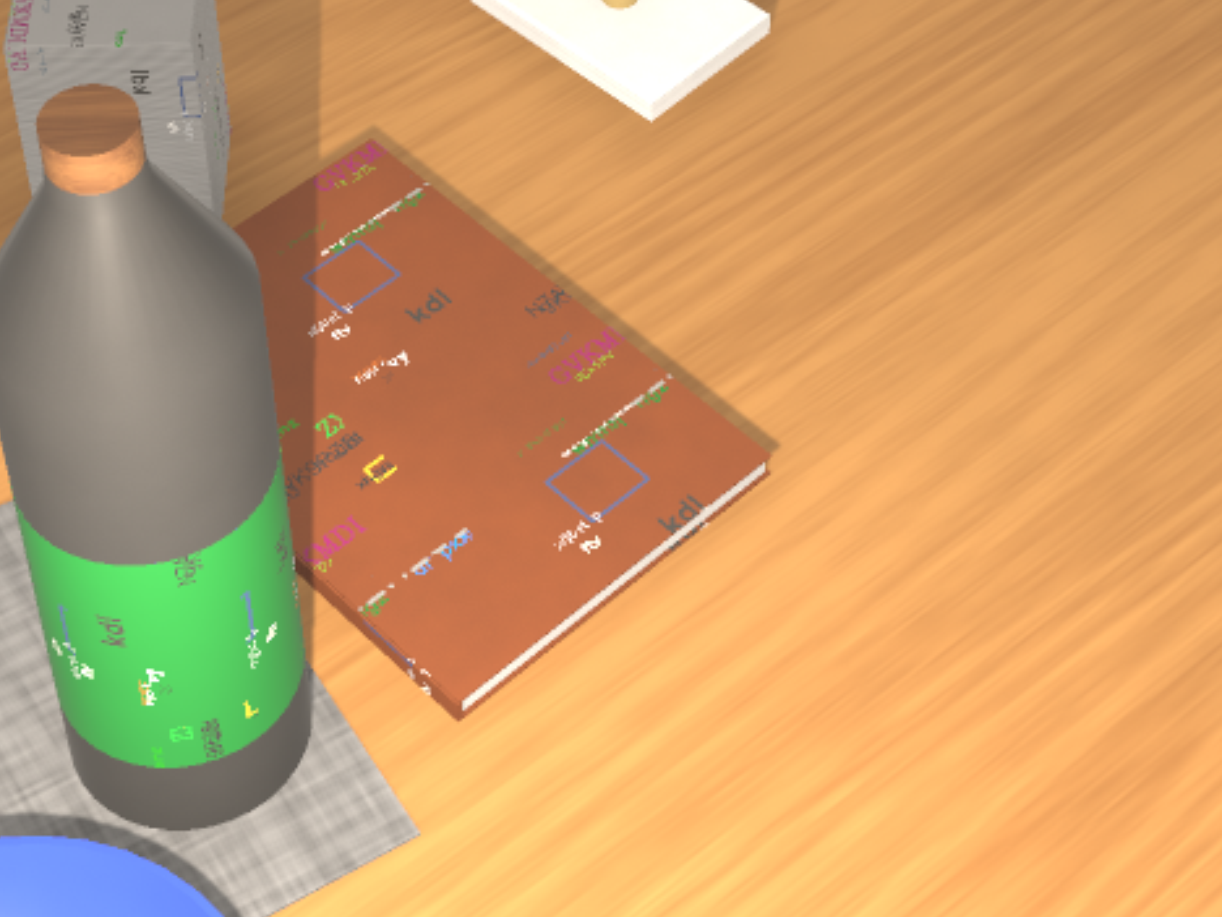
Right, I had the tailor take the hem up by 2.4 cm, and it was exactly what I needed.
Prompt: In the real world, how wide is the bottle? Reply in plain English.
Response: Somewhere near 8.4 cm.

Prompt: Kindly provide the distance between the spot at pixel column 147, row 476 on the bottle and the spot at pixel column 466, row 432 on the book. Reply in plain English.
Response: roughly 26.7 cm

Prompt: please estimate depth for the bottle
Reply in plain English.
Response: Roughly 91.9 cm.

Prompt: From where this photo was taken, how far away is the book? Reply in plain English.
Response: Around 117.2 cm.

